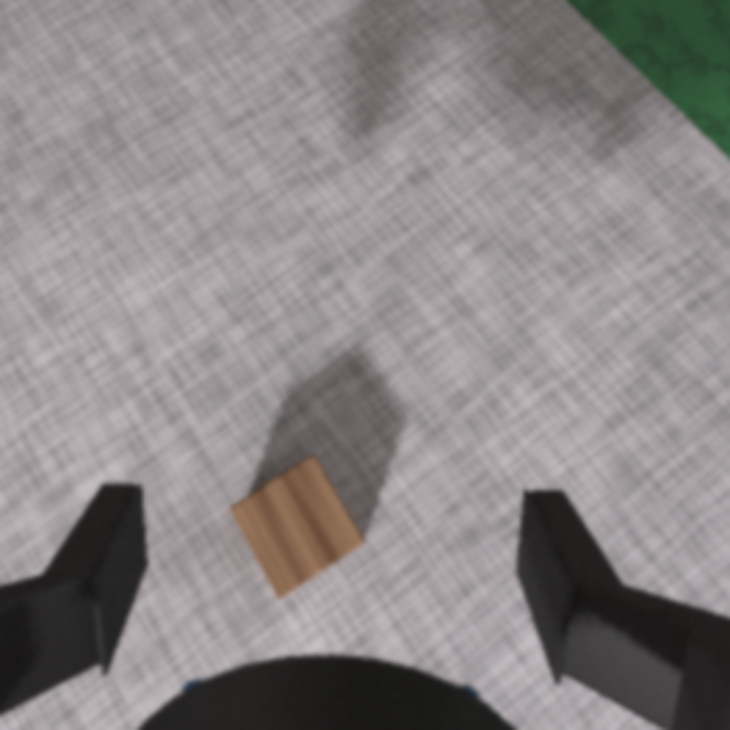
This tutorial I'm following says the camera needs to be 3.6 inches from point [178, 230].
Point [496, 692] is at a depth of 10.3 inches.
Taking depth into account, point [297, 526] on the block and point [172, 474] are 2.5 inches apart.
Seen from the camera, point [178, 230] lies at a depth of 11.4 inches.
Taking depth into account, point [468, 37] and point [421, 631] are 9.8 inches apart.
